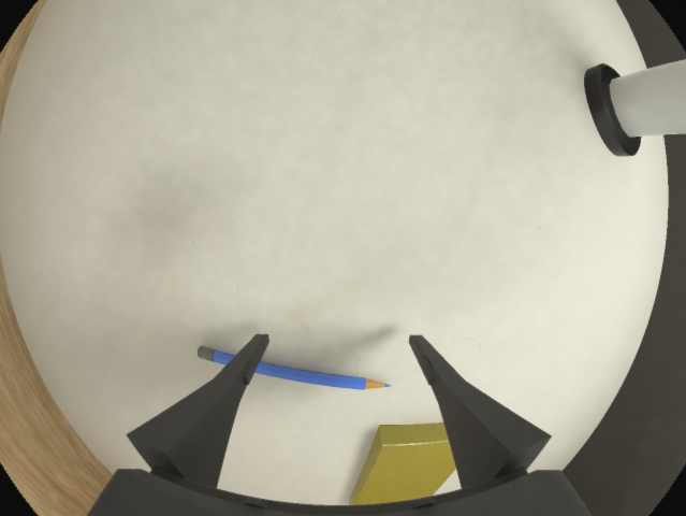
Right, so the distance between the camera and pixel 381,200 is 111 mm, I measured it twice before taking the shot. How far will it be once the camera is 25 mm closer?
86 mm
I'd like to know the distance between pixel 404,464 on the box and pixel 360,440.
approximately 39 mm
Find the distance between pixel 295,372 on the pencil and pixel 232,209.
approximately 93 mm
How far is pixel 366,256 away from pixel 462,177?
approximately 62 mm
